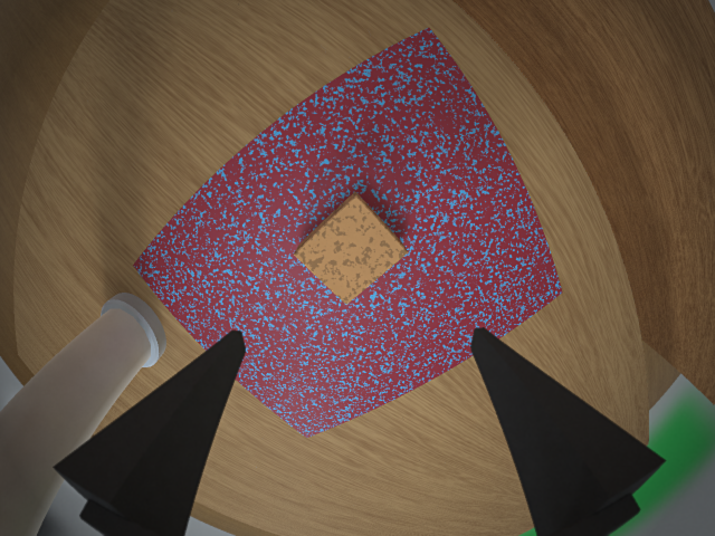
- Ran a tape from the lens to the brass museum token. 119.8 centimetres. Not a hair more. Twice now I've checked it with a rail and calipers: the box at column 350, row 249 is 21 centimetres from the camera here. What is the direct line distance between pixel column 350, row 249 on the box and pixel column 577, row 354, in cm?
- Straight line: 34.3 centimetres.
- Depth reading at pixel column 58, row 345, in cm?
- The camera is 28.2 centimetres from pixel column 58, row 345.
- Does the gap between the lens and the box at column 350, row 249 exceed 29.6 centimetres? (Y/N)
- N.
